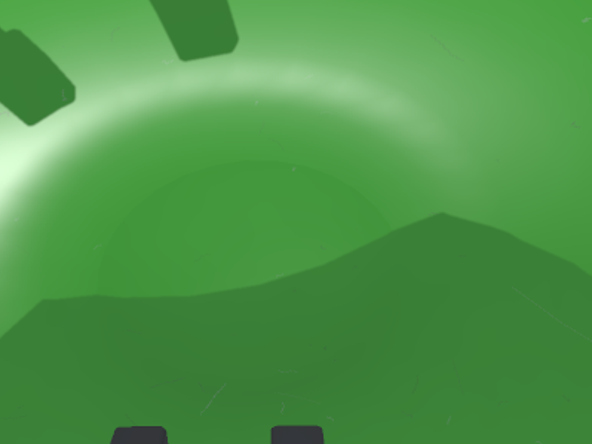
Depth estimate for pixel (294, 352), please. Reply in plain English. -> Relative to the camera, pixel (294, 352) sits at a depth of 0.131 m.
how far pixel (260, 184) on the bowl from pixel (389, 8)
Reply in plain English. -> Between pixel (260, 184) on the bowl and pixel (389, 8), the distance is 0.047 m.
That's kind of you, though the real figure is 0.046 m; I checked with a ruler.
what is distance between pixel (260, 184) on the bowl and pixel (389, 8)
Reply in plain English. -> In the real scene, pixel (260, 184) on the bowl and pixel (389, 8) are separated by 0.046 m, point to point.
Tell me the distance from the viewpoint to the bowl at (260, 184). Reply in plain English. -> Along the camera's viewing axis, the bowl at (260, 184) is 0.1 m out.
